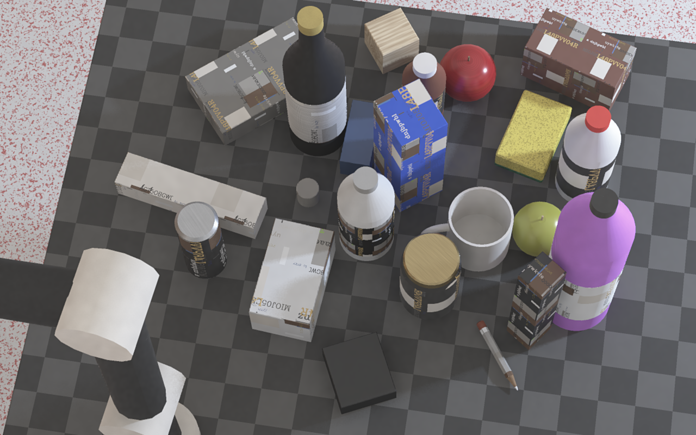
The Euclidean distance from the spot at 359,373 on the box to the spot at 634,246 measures 1.3 feet.
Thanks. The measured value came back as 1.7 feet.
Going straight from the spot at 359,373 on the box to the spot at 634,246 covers 1.7 feet.
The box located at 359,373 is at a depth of 9.1 feet.
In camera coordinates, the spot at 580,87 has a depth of 9.7 feet.
